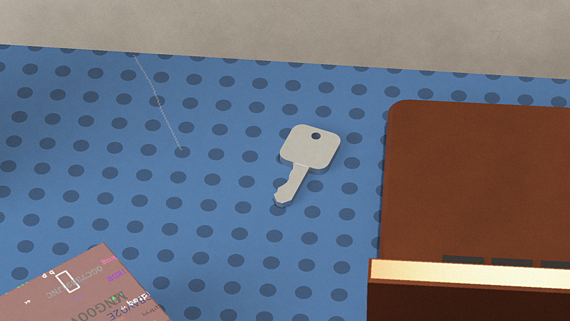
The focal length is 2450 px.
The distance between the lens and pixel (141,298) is 90.6 centimeters.
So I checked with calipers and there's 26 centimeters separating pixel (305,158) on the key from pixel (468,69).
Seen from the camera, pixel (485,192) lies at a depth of 98.7 centimeters.
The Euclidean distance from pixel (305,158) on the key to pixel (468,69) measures 26 centimeters.
